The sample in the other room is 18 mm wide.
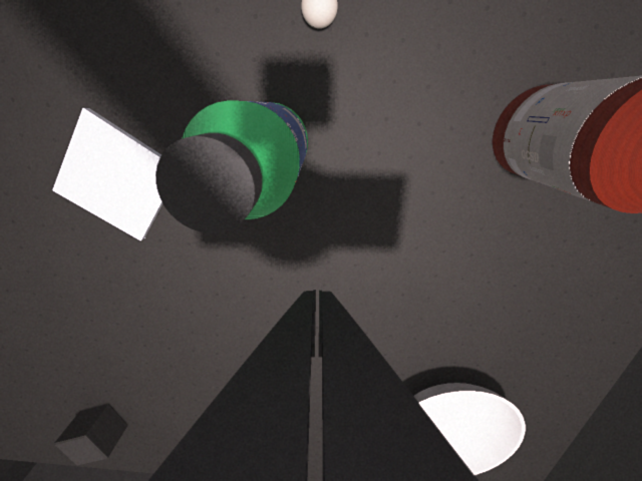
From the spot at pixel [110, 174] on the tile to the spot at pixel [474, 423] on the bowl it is 404 mm.
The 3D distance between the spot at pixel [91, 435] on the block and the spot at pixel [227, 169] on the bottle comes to 350 mm.
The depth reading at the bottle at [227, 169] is 91 mm.
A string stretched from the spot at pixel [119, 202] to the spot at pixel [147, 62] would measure 99 mm.
